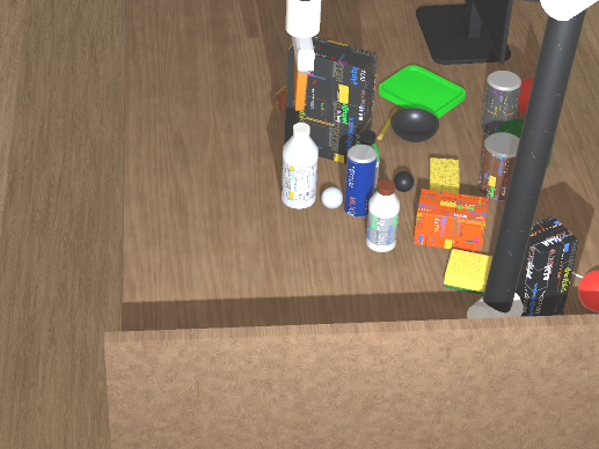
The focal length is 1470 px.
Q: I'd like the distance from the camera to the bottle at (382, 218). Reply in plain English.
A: The depth at the bottle at (382, 218) is 2.56 m.
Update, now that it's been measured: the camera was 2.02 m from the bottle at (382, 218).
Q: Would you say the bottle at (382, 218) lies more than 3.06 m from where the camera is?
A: No.
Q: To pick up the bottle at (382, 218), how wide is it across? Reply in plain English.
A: The bottle at (382, 218) has a width of 0.04 m.
